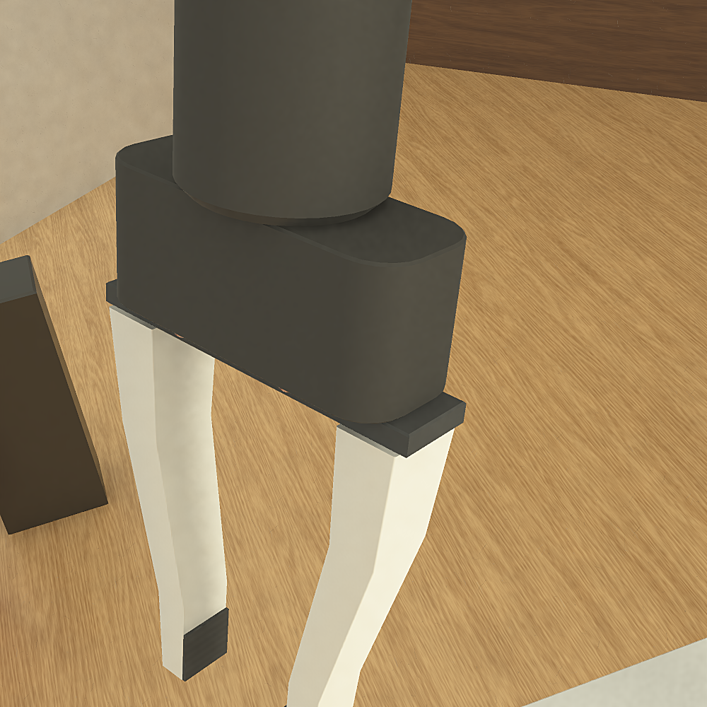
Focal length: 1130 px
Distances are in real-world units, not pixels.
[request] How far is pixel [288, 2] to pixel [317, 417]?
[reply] around 1.849 metres
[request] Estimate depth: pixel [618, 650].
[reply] around 1.531 metres
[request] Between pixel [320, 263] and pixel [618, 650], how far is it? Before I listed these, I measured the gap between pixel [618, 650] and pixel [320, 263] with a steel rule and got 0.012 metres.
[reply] It looks closer to 1.419 metres, so I'd double-check that 0.012 metres.
